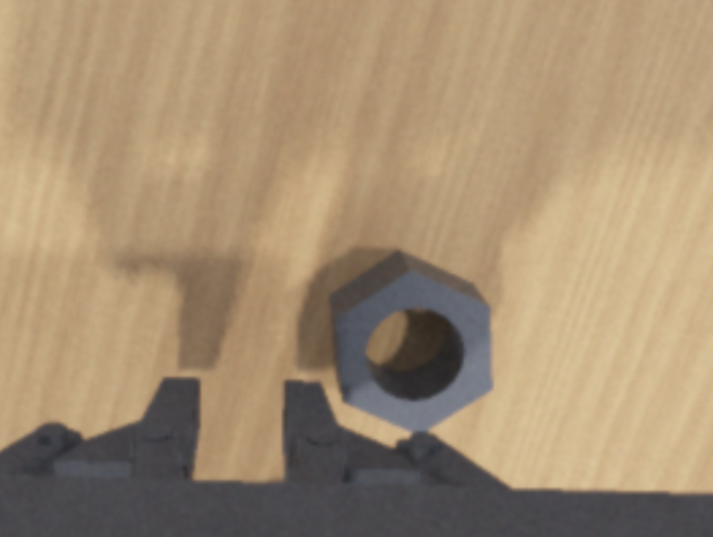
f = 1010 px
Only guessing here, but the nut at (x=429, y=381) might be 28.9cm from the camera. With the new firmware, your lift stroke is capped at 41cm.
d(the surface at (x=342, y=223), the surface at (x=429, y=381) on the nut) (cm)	3.1
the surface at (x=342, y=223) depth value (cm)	17.7
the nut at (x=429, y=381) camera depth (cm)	17.9
